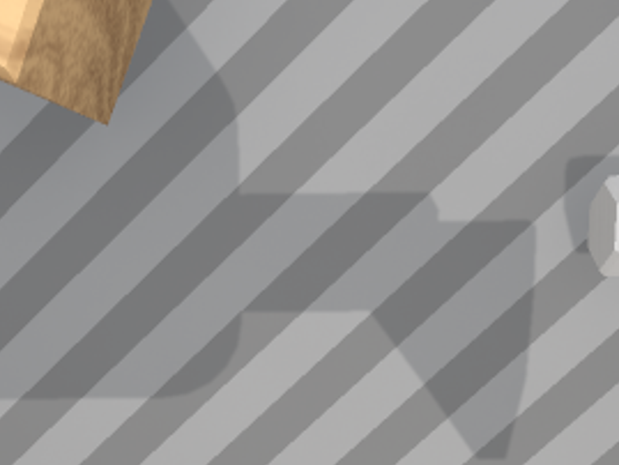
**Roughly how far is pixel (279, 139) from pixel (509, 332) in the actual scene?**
About 5.8 cm

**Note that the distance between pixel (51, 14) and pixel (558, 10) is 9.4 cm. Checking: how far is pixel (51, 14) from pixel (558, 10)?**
9.4 cm

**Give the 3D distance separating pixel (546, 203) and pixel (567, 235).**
About 0.8 cm

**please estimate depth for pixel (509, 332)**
About 15.8 cm

